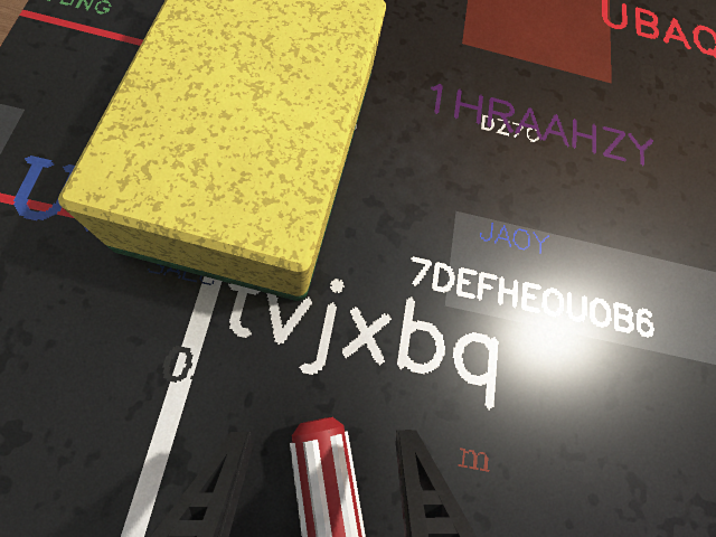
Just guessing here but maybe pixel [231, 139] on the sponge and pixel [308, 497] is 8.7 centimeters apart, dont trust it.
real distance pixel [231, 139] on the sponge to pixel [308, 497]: 10.6 centimeters
